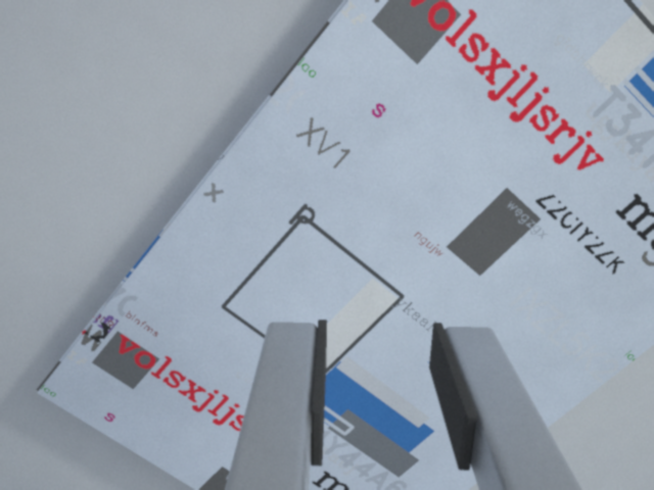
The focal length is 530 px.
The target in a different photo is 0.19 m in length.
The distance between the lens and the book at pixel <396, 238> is 0.17 m.
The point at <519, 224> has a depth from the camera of 0.168 m.
